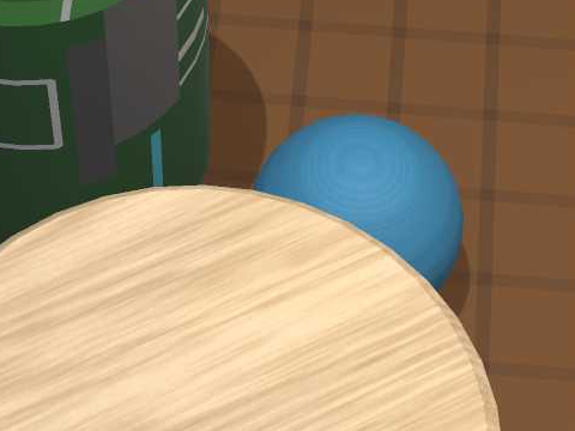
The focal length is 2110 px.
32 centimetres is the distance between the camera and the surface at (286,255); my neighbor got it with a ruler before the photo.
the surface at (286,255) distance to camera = 32 centimetres
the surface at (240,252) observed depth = 32 centimetres
